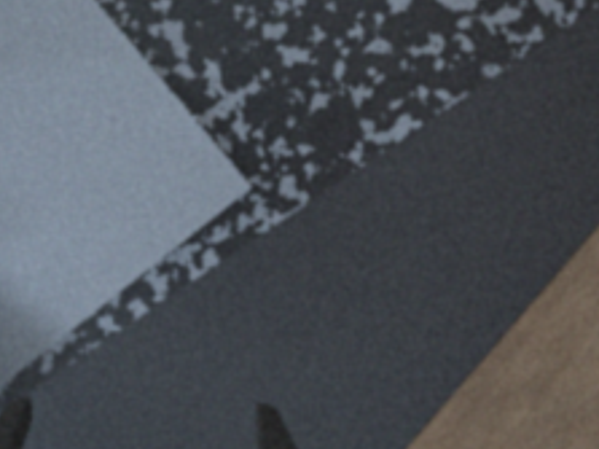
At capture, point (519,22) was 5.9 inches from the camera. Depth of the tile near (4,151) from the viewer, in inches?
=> 5.7 inches
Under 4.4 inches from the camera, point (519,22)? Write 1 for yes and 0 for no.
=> 0
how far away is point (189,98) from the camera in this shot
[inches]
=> 5.8 inches
